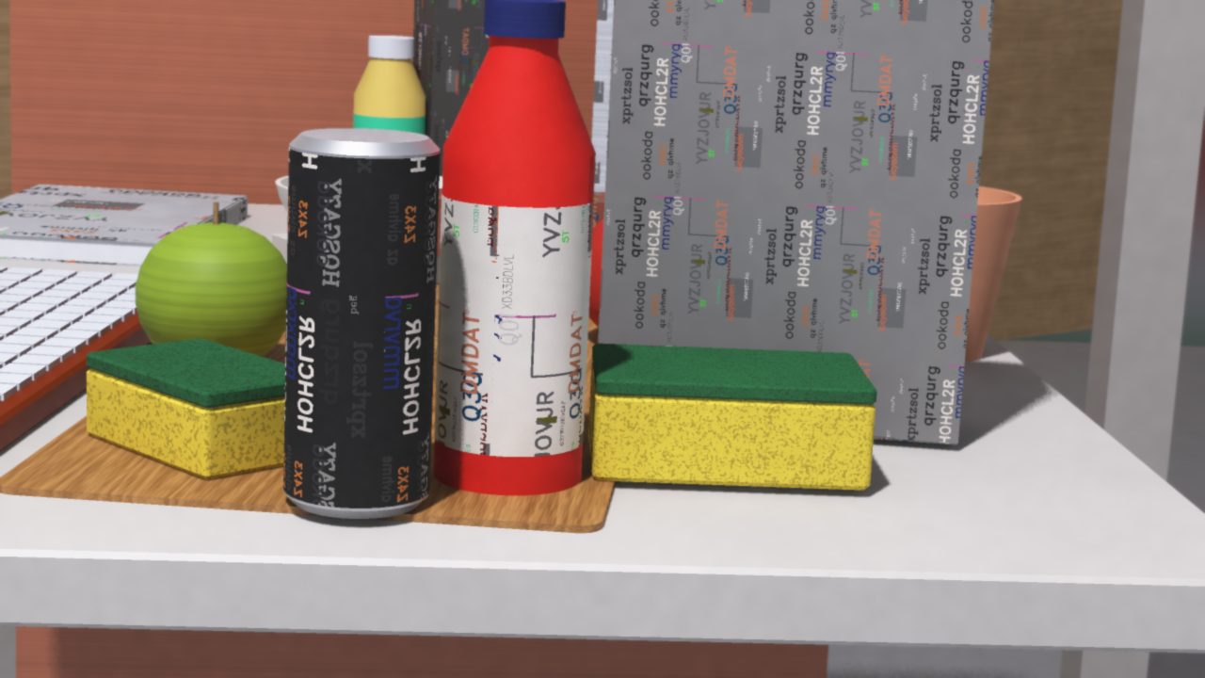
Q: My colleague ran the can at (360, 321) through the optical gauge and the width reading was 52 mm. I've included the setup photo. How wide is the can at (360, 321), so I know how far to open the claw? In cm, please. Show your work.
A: Actual size ≈ 5.2 cm (as stated)
Answer: 5.2 cm
